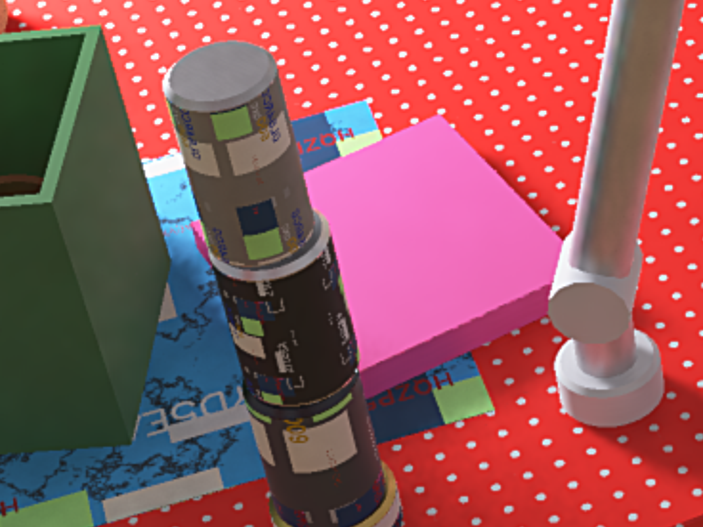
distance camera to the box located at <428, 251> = 5.9 feet.
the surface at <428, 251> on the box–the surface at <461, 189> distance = 0.2 feet.
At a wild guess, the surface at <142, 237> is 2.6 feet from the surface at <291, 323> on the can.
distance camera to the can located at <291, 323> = 4.9 feet.
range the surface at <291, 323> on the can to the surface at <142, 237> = 1.2 feet.
